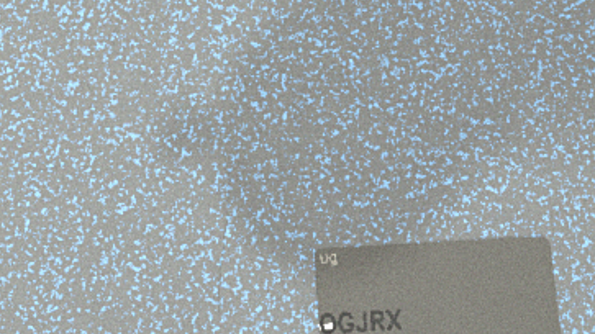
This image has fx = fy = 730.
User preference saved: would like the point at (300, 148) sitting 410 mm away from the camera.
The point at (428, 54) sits 274 mm from the camera.
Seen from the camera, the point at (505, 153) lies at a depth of 273 mm.
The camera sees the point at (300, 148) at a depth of 263 mm.
